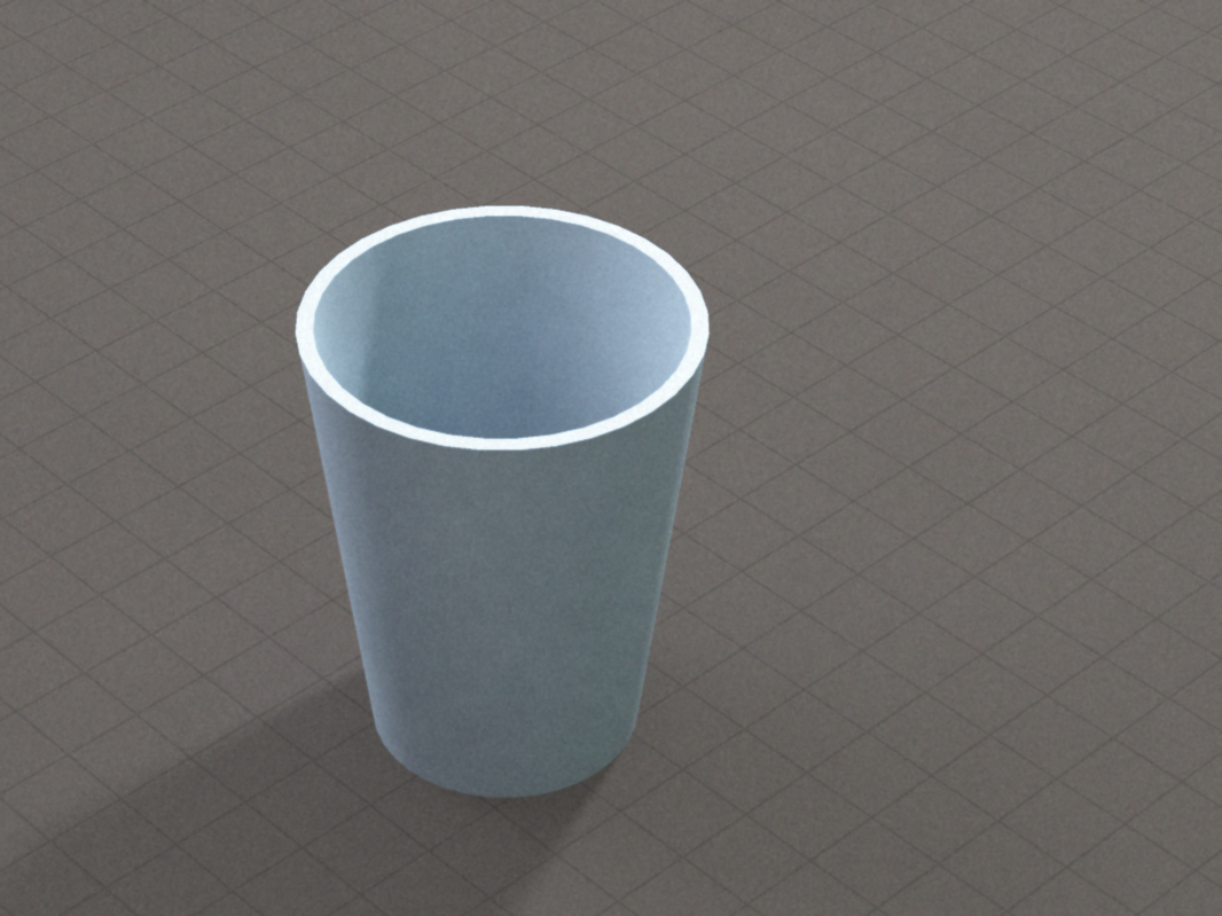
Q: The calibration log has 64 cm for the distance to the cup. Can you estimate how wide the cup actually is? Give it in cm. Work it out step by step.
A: Depth = 64.0 cm (given)
Edges: (337, 534), (683, 463)
Size in the image = sqrt((683 - 337)**2 + (534 - 463)**2) = 353 px
Focal length ~ 3540 px
Real size = depth * size in the image / focal length = 64.0 * 353 / 3540 = 6.4 cm
